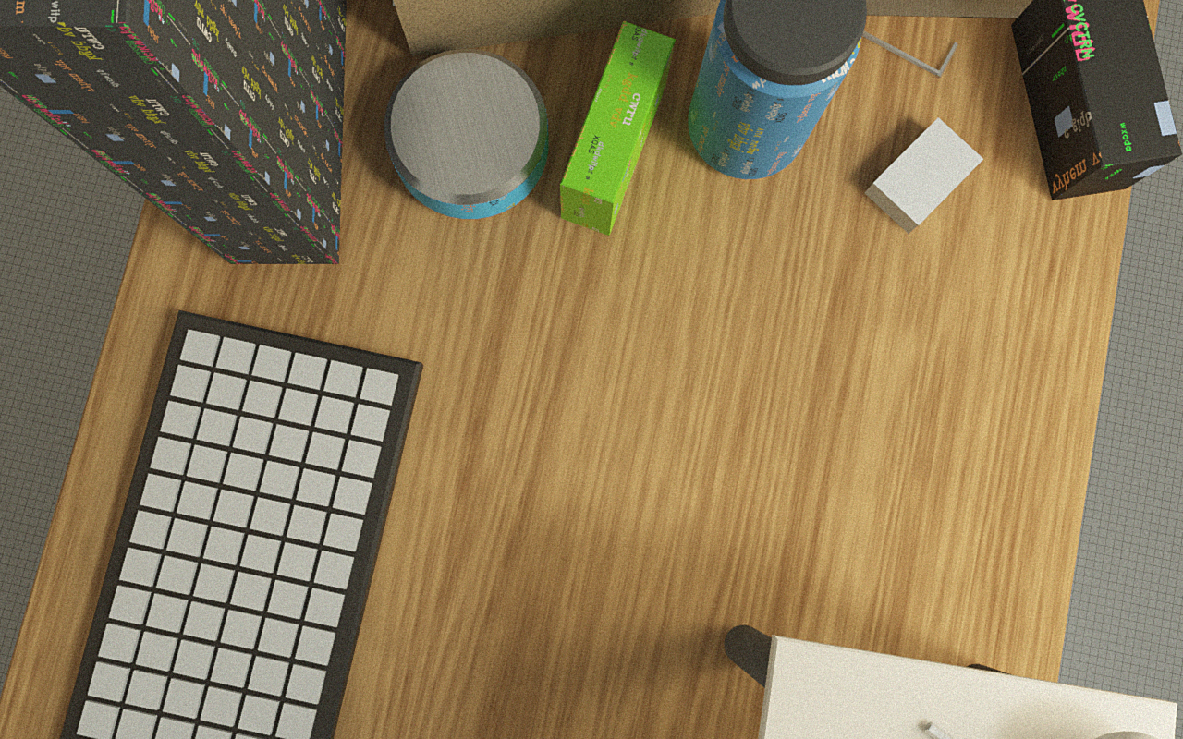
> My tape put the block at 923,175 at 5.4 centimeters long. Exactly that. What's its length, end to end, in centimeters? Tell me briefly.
The true length of the block at 923,175, not its pixel size, is 5.4 centimeters.
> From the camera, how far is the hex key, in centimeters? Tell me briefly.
The range from the camera to the hex key is 58 centimeters.
